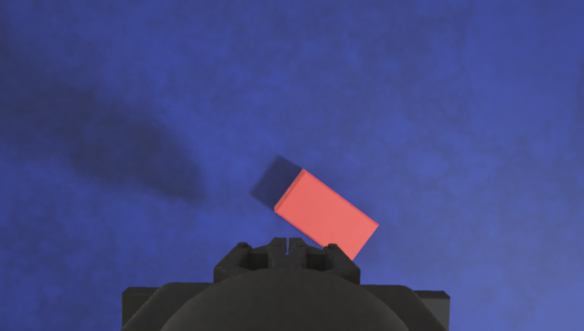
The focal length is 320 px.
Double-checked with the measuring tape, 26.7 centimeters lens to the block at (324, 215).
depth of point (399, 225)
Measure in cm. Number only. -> 29.3
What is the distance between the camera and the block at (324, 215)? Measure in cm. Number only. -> 26.7
